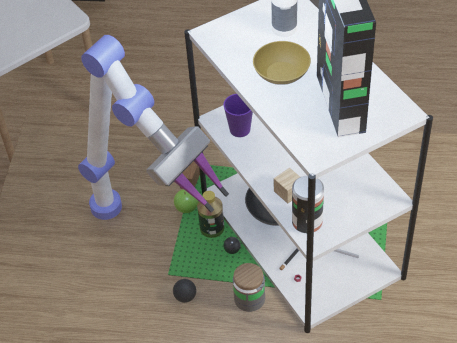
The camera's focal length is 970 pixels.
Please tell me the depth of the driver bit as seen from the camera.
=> 235 cm
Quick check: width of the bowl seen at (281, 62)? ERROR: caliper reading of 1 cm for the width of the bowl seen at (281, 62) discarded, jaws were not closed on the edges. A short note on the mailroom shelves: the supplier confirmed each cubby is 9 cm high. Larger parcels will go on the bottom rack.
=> 12 cm
